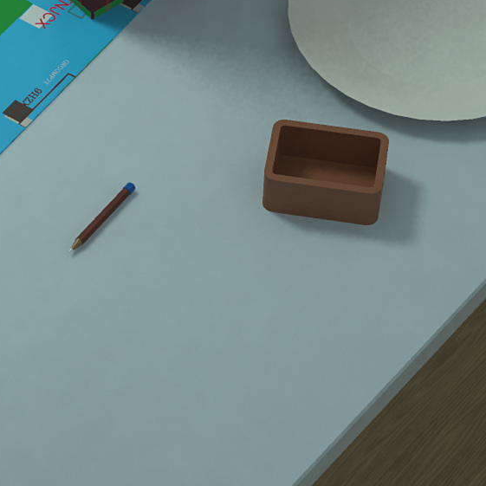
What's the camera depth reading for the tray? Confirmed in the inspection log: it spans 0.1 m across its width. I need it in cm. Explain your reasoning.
Physical size = 10.0 cm (your figure)
Edge pixels: (265, 163), (383, 180)
Size in pixels = √((383 - 265)² + (180 - 163)²) = 119 px
Focal length ≈ 2330 px
Depth = focal length × physical size / size in pixels = 2330 × 10.0 / 119 = 195.8 cm
